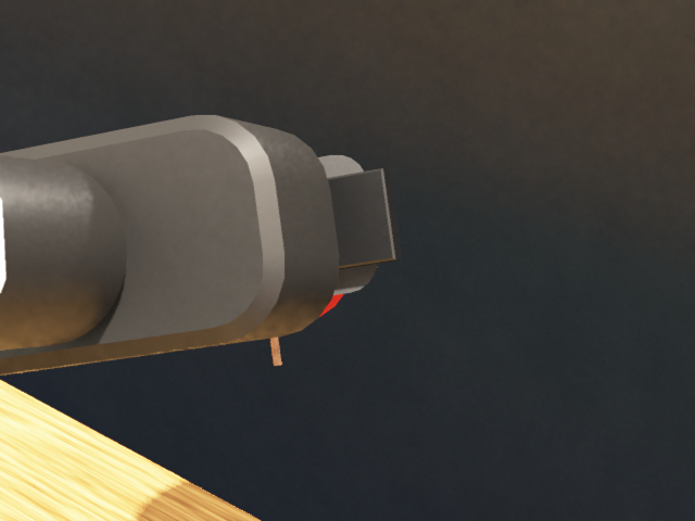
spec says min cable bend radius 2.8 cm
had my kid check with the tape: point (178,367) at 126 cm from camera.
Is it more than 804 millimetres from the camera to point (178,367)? yes
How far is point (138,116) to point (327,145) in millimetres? 193
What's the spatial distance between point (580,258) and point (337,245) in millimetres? 515
